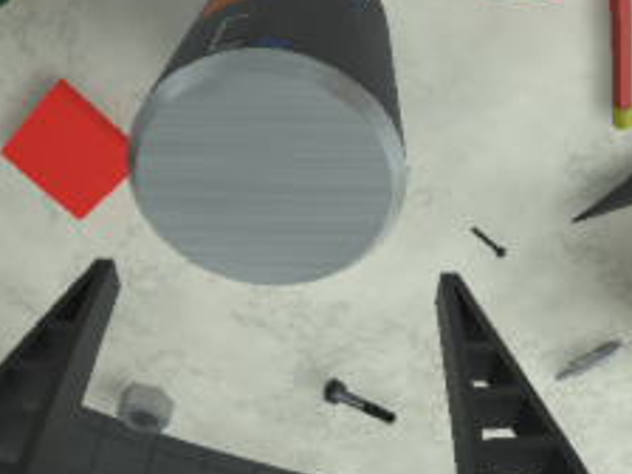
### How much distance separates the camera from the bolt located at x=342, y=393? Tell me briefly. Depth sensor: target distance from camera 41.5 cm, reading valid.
It's 41.5 cm away.

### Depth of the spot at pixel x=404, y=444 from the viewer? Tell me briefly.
Depth: 47.8 cm.

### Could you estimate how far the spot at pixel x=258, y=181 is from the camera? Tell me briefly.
Depth: 17.6 cm.

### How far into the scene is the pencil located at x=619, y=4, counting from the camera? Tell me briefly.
That's 24.2 cm.

